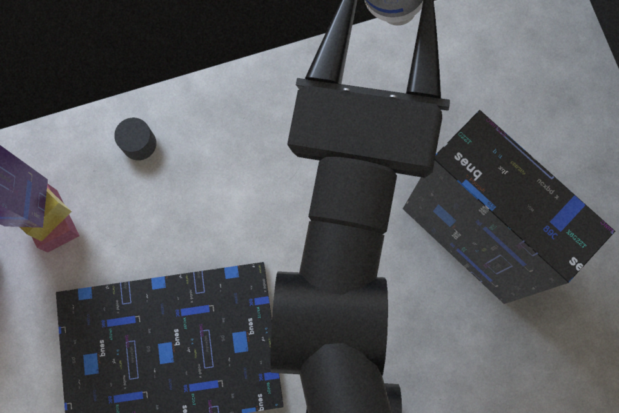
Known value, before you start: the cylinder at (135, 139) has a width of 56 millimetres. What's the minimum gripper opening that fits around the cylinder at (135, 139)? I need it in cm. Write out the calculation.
True size ≈ 5.6 cm (as stated)
Answer: 5.6 cm
